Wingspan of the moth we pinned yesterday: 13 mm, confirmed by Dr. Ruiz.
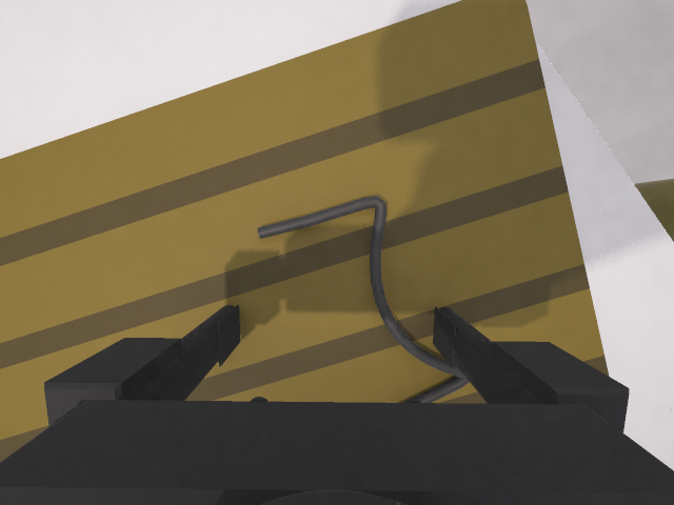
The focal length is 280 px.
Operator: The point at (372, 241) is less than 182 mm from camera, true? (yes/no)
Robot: yes
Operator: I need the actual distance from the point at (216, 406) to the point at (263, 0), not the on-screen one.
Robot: 168 mm
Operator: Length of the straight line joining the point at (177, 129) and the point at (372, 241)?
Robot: 110 mm
